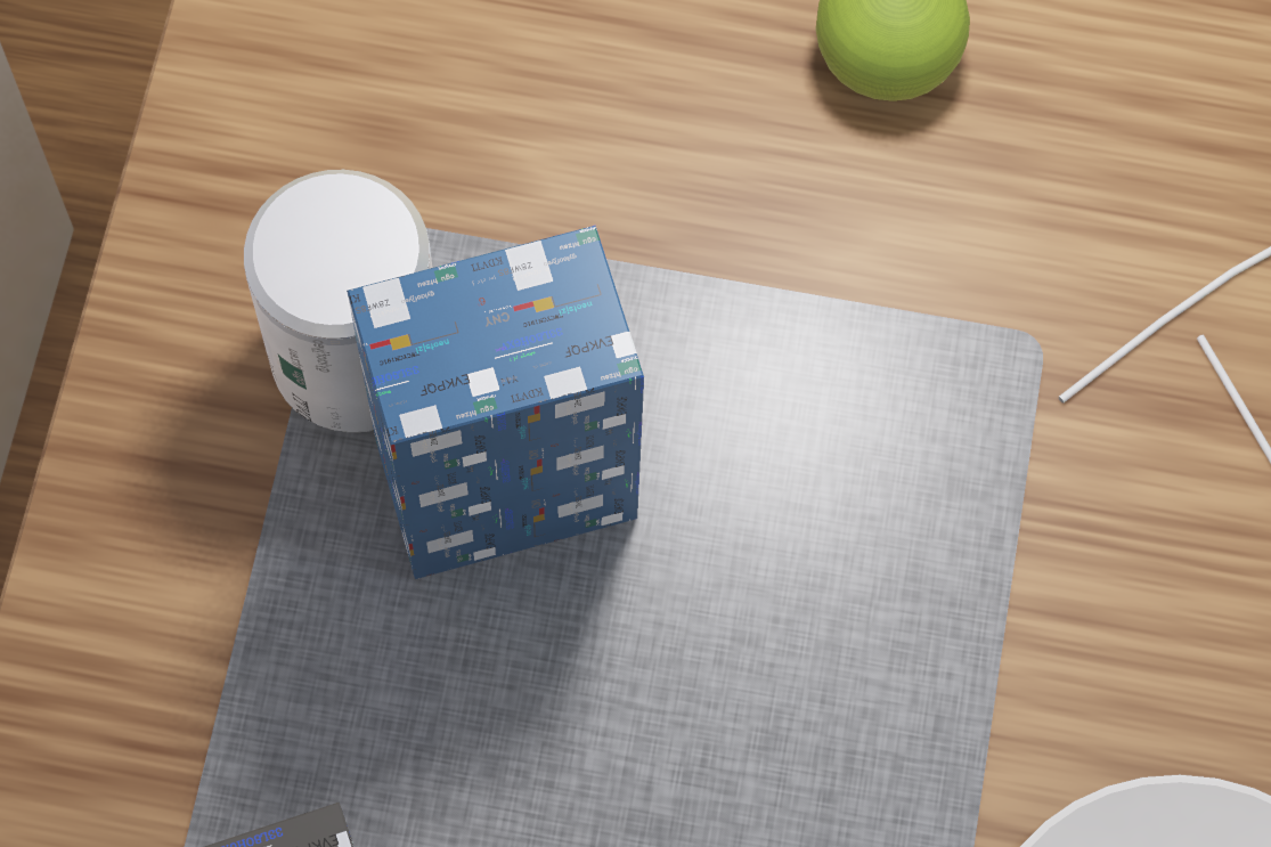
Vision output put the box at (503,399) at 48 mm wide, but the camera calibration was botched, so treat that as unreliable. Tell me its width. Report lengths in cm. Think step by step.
Distance from the camera ≈ 105.1 cm
Opposite edges: (376, 436), (639, 364)
Size in the image = √((639 - 376)² + (436 - 364)²) = 273 px
Focal length ≈ 2820 px
Physical size = distance from the camera × size in the image / focal length = 105.1 × 273 / 2820 = 10.2 cm
